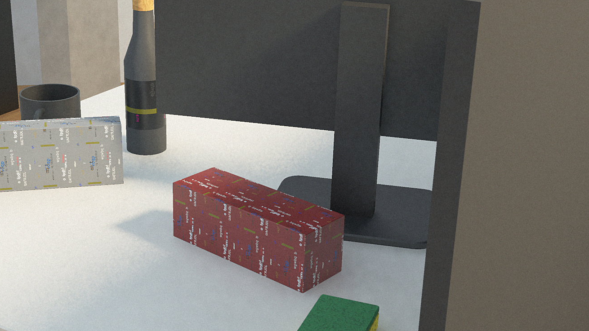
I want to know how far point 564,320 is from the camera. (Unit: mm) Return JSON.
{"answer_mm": 1168}
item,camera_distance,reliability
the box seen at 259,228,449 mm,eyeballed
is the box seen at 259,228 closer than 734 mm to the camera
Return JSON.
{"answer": false}
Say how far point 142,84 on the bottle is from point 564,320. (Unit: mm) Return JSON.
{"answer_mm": 663}
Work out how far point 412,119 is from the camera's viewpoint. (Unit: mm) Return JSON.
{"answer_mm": 1158}
